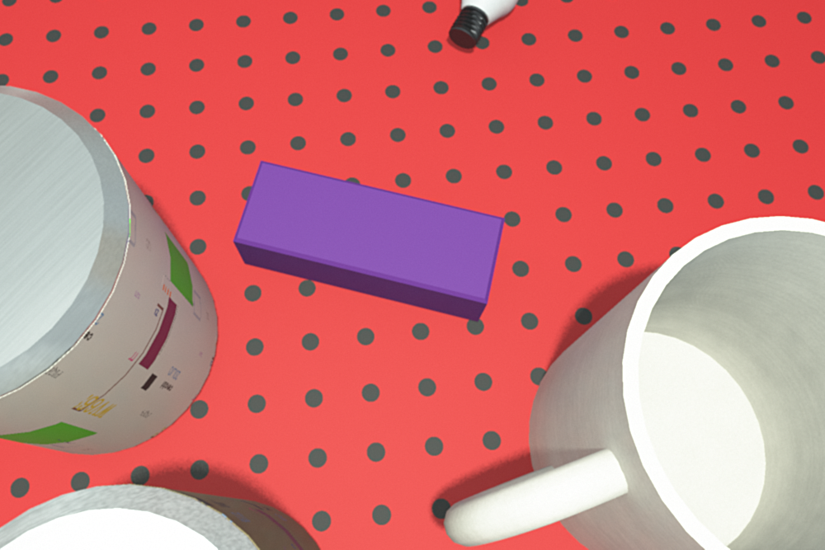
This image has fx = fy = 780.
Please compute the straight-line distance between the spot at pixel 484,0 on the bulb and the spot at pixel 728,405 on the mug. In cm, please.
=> 16.5 centimetres.
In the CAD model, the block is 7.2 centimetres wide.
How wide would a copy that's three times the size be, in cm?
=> 21.6 centimetres.
